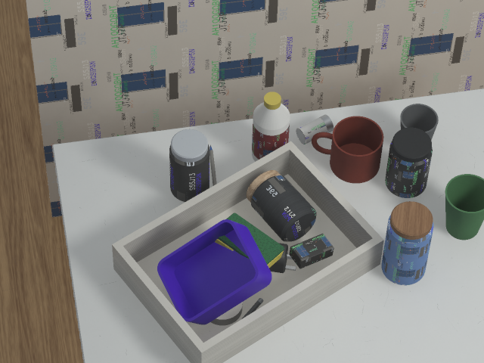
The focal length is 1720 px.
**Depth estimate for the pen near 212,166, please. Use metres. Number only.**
3.08

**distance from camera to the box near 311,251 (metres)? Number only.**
2.91

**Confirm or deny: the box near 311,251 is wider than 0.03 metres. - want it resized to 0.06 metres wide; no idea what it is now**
Yes

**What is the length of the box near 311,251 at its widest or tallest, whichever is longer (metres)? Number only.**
0.07

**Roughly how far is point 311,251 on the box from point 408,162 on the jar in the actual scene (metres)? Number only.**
0.24

